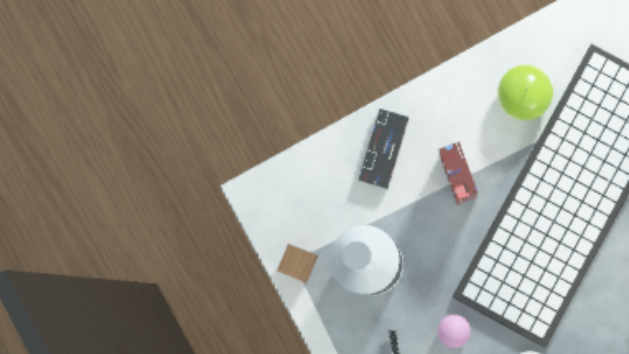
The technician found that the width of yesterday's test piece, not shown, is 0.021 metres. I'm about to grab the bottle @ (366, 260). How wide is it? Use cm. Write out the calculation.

Distance from the camera ≈ 165.5 cm
Opposite edges: (330, 260), (402, 260)
Apparent size = 402 - 330 = 72 px
Focal length ≈ 1510 px
Real size = distance from the camera × apparent size / focal length = 165.5 × 72 / 1510 = 7.9 cm
